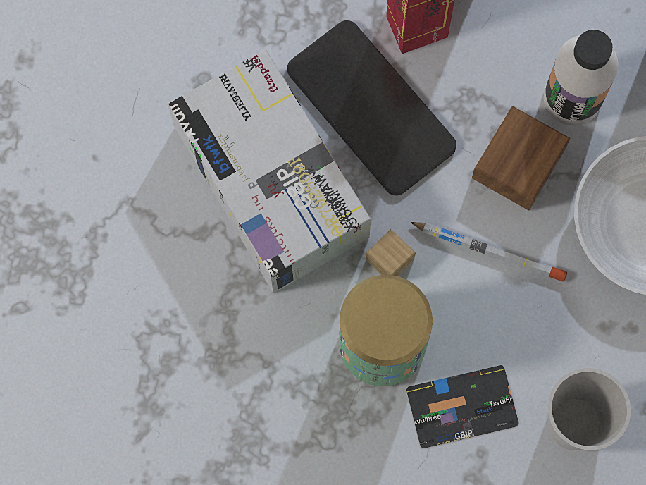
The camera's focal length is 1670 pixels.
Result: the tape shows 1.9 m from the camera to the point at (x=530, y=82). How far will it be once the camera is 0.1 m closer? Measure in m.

1.8 m

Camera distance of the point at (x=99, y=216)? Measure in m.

1.87 m

